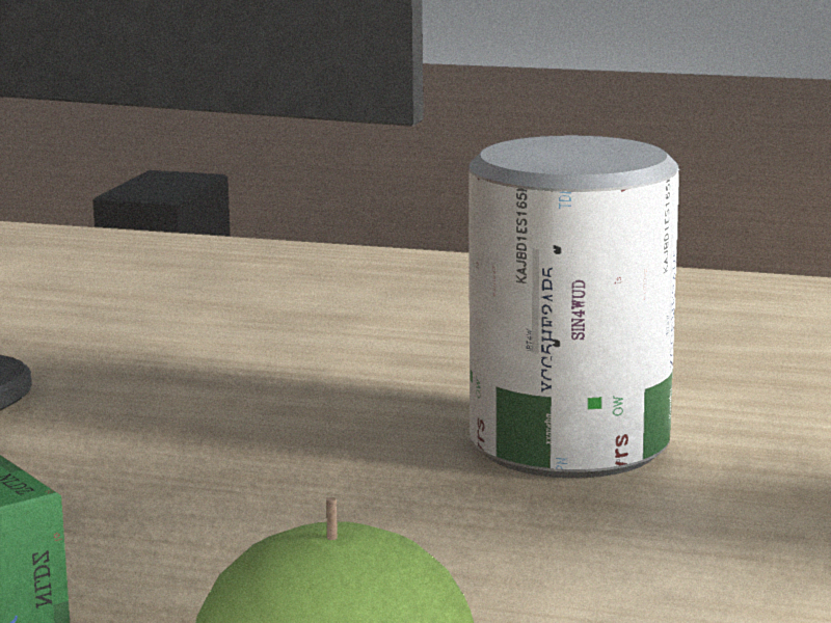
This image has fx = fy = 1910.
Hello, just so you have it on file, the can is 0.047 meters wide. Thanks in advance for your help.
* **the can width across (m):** 0.047
